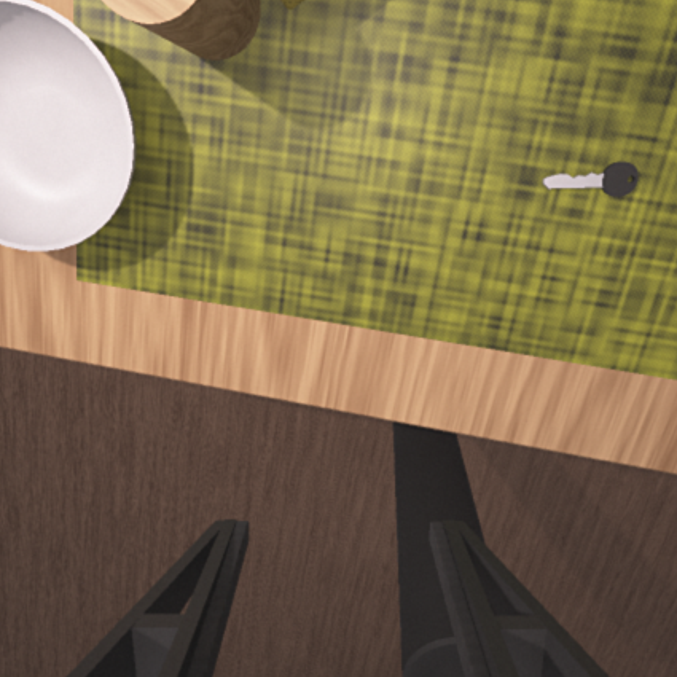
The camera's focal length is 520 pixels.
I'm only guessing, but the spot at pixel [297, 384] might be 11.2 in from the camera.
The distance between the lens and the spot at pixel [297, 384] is 14 in.
